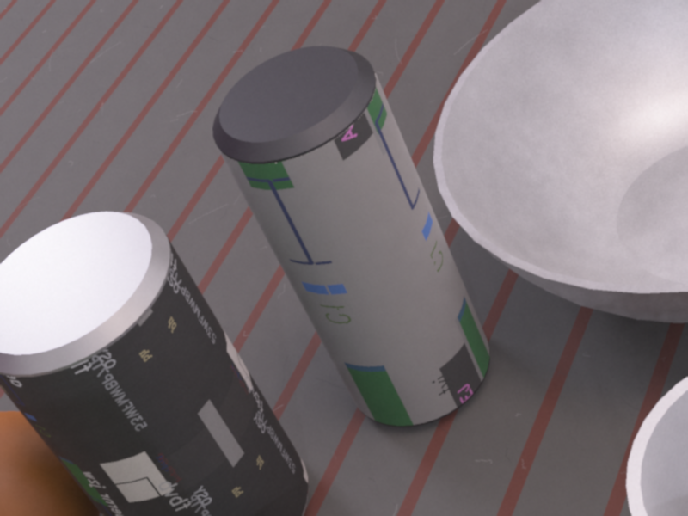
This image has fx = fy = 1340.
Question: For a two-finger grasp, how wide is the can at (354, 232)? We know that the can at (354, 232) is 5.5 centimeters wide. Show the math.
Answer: Real size ≈ 5.5 cm (as stated)
There's nothing to calculate: the width is 5.5 cm.
